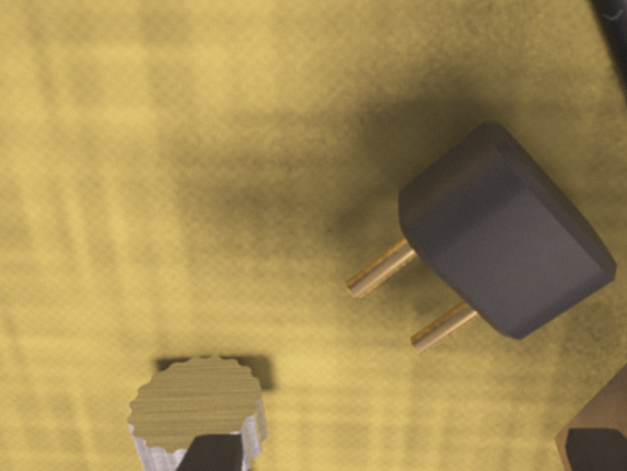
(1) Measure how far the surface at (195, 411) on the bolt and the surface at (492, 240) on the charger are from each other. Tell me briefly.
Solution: Estimated: 7.3 cm.
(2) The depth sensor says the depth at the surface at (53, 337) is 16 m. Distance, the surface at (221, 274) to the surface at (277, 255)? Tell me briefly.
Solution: About 1.3 cm apart.
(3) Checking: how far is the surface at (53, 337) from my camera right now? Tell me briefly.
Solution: I think there's been a mix-up: it looks like 15.5 cm, not 16 m.
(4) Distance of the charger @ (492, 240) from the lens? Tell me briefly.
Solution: I'd say 10.9 cm.
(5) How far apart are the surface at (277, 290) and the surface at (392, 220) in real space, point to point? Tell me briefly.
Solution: Estimated: 3 cm.
